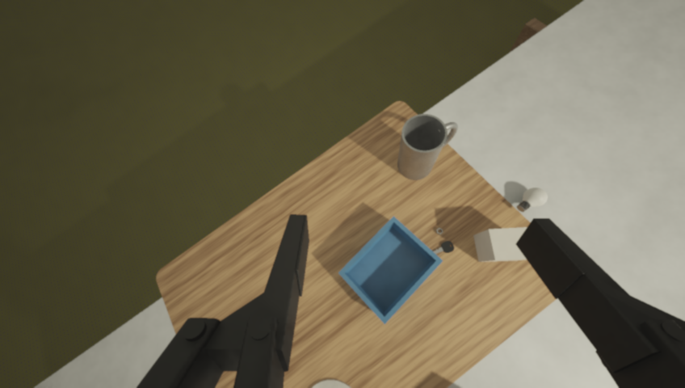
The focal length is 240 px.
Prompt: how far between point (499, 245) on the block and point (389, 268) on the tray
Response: 16.7 centimeters

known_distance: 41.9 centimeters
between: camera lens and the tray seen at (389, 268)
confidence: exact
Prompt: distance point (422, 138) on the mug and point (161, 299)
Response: 57.9 centimeters

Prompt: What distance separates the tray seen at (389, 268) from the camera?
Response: 41.9 centimeters

